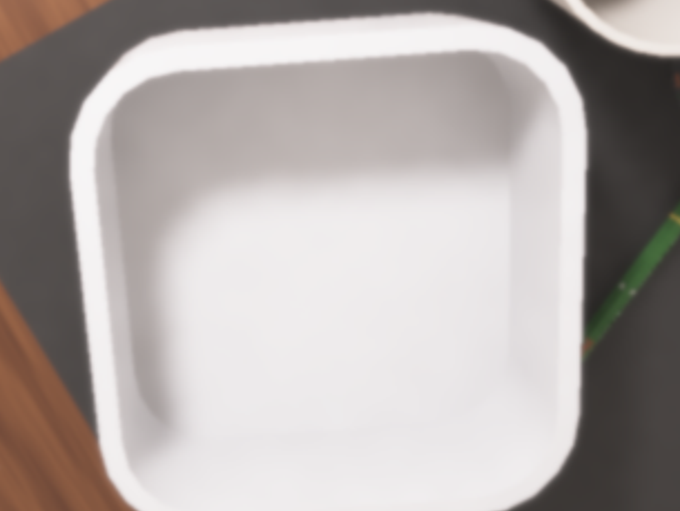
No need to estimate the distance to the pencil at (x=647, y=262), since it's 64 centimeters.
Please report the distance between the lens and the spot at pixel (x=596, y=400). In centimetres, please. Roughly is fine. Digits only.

67

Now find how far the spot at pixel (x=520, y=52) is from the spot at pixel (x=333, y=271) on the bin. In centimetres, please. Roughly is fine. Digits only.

17

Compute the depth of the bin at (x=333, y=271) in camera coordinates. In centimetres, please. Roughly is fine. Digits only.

63

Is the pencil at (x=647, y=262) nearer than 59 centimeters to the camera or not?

nope

